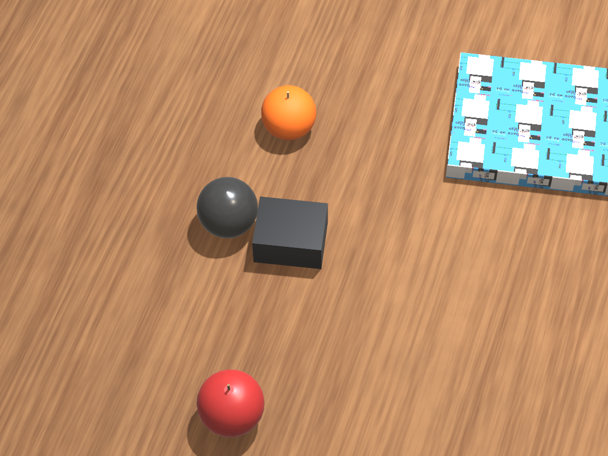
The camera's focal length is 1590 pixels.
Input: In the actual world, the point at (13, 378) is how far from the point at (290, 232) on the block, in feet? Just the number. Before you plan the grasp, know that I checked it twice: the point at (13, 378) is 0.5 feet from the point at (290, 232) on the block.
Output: 0.5
